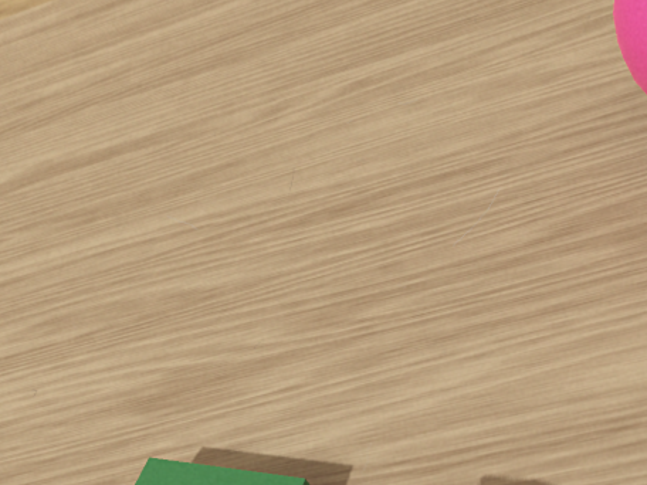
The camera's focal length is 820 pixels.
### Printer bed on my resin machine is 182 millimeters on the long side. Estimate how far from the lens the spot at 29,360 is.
259 millimeters.

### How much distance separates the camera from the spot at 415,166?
255 millimeters.

